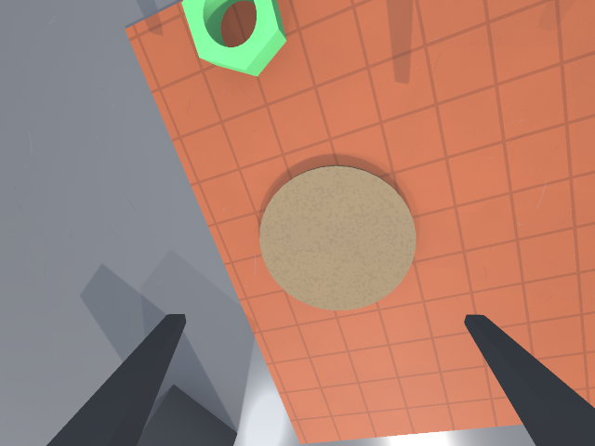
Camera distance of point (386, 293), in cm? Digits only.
17.9
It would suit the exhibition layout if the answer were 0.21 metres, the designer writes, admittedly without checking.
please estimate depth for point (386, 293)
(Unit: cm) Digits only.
17.9
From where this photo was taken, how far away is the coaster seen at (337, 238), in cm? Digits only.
17.3
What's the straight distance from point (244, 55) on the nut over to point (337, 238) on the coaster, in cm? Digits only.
10.3
